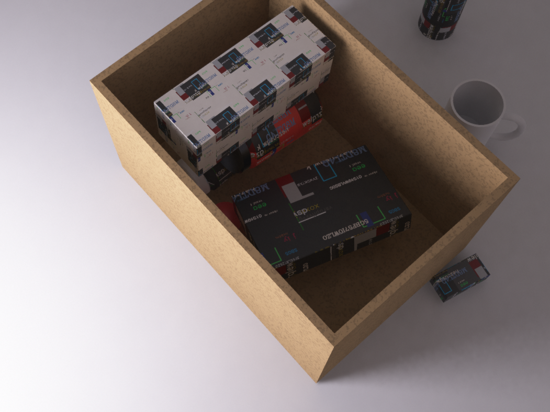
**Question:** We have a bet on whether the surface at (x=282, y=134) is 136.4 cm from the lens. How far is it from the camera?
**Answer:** 90.6 cm

